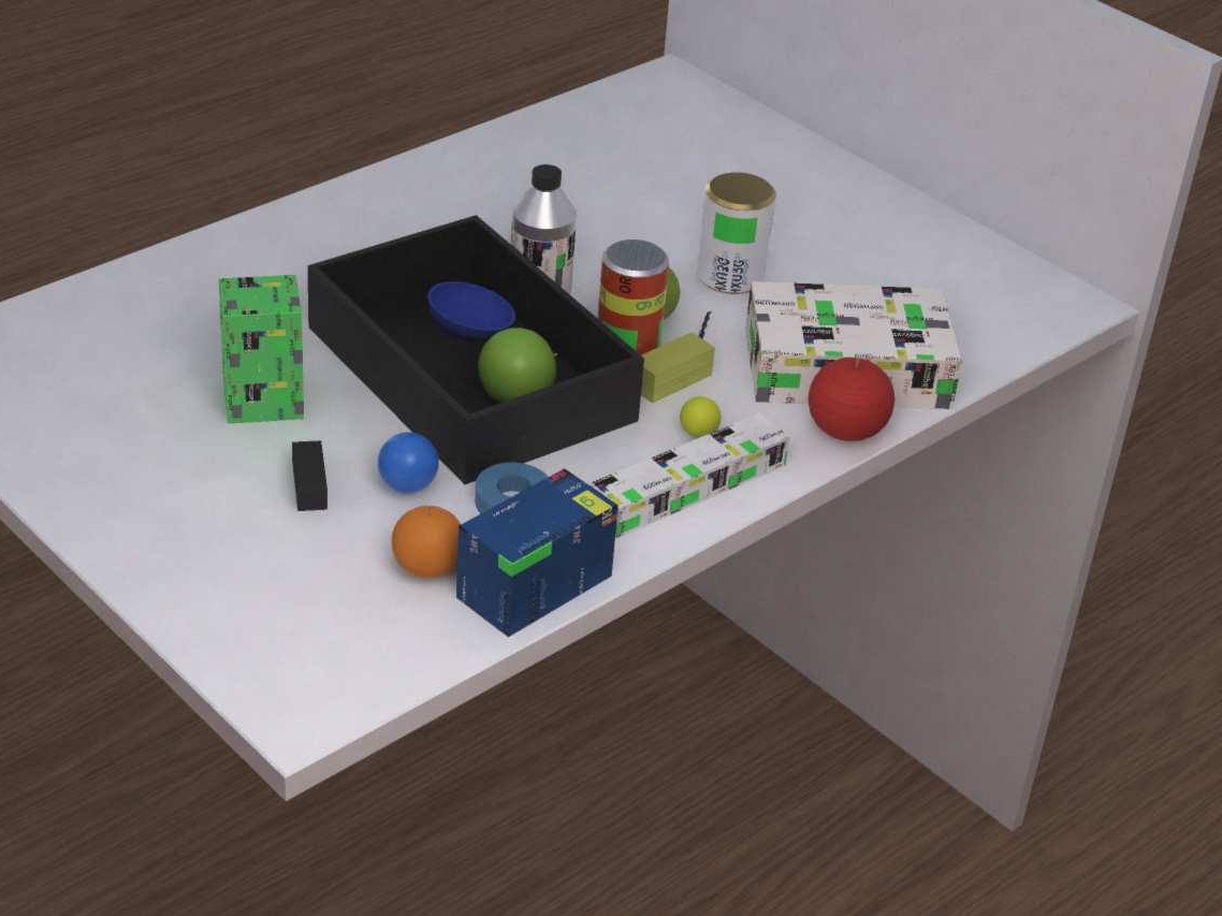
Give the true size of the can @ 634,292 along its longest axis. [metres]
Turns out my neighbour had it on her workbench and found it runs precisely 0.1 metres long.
0.1 metres
